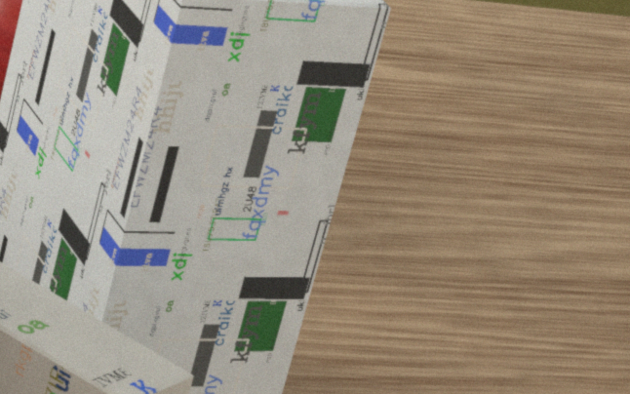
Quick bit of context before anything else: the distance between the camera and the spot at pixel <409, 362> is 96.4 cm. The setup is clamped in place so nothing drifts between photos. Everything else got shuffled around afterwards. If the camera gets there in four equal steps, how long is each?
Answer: 24.1 cm
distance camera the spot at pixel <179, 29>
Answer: 78 cm
